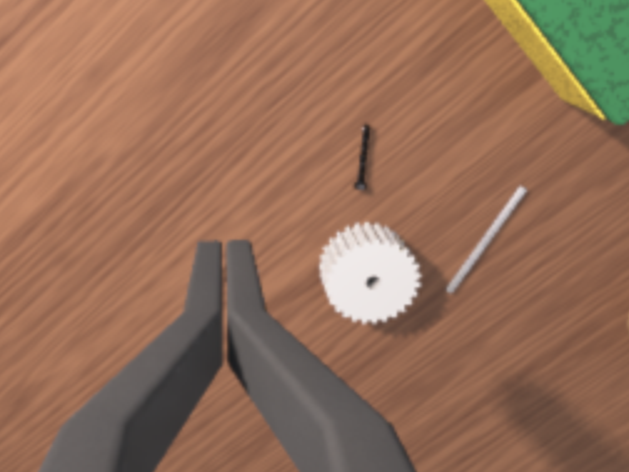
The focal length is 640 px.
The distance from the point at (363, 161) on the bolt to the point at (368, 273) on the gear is 45 millimetres.
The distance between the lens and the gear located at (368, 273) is 270 millimetres.
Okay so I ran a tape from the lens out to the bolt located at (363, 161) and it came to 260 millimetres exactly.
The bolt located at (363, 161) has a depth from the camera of 260 millimetres.
